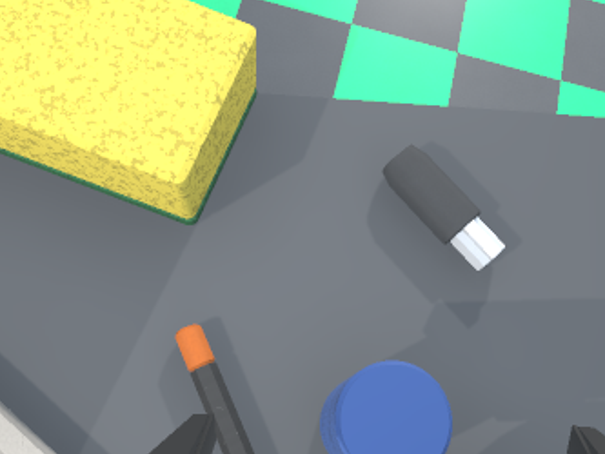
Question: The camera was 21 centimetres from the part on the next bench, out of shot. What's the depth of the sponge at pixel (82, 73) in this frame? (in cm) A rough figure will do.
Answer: 19 centimetres

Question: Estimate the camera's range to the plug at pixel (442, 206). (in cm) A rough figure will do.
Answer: 21 centimetres

